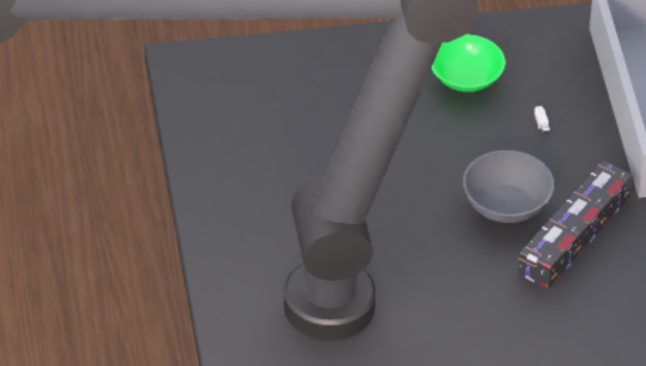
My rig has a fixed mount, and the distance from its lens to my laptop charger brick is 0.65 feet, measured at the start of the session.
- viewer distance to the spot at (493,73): 16 feet
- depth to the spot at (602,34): 16 feet
